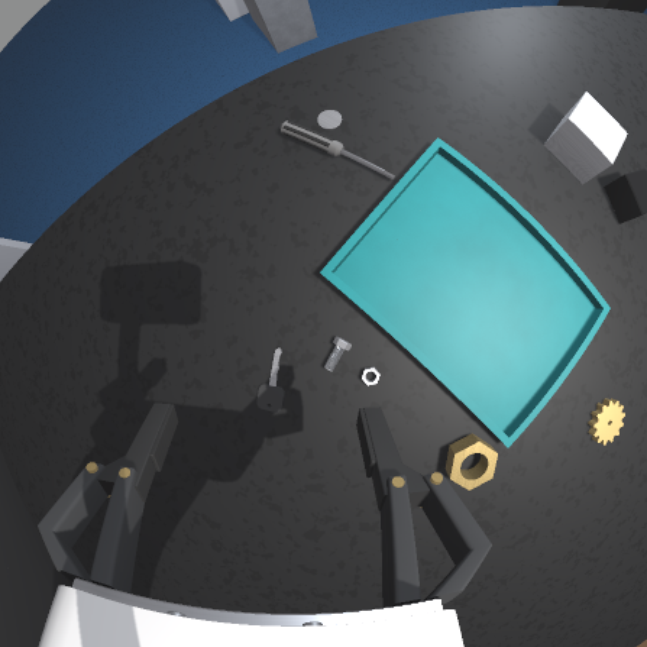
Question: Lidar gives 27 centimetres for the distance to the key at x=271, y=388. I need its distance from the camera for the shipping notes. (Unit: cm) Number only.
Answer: 27

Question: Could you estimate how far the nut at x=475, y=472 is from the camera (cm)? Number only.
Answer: 24.1

